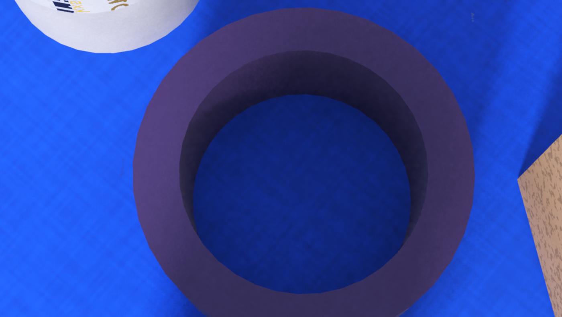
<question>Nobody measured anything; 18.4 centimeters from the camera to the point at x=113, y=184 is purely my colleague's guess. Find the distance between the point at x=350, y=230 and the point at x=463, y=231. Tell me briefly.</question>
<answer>They're about 5.8 centimeters apart.</answer>
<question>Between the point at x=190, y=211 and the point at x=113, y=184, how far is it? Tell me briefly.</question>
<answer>Close to 3.7 centimeters.</answer>
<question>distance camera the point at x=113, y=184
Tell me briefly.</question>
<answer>About 37.6 centimeters from the camera.</answer>
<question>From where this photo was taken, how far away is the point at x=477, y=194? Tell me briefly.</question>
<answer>It's about 37.4 centimeters away.</answer>
